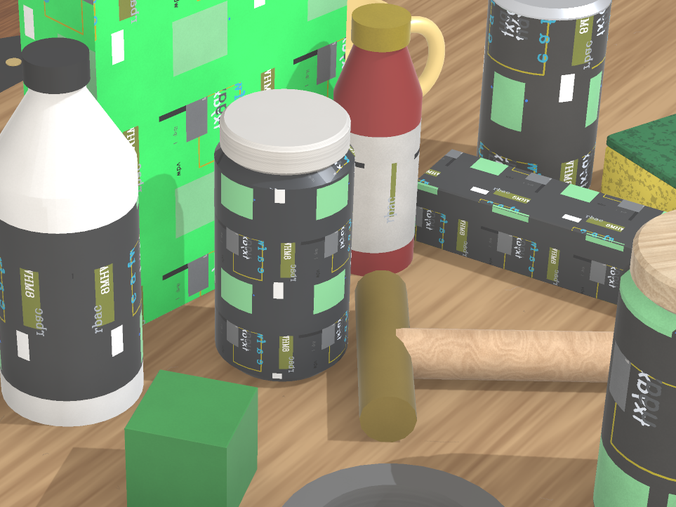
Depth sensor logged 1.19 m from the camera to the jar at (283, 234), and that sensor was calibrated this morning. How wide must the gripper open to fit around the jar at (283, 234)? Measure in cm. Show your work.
Distance: about 119.0 cm (as stated)
Edges: (214, 235), (352, 235)
Size in the image = 352 - 214 = 138 px
Focal length: about 2010 px
Physical size = distance * size in the image / focal length = 119.0 * 138 / 2010 = 8.2 cm
